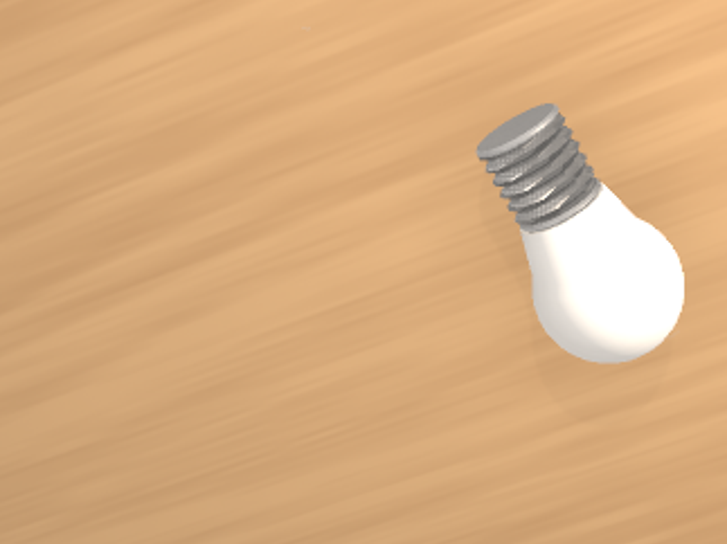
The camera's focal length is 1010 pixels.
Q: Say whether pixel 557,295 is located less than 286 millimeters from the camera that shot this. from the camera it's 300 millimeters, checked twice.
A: no
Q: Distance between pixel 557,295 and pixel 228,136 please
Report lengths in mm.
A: 119 millimeters
